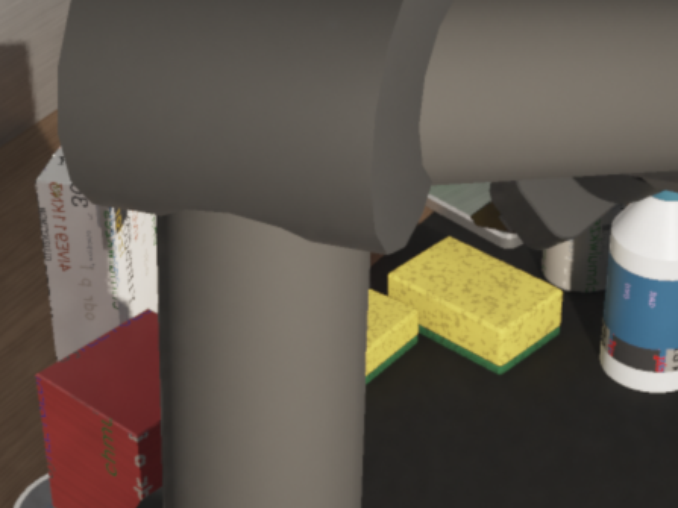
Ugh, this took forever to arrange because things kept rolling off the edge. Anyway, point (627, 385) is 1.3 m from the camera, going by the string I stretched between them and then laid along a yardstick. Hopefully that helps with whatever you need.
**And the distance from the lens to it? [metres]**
No need to estimate: it's 1.3 m.

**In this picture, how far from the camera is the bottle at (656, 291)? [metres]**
1.247 m from the camera.

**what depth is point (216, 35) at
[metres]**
0.656 m from the camera.

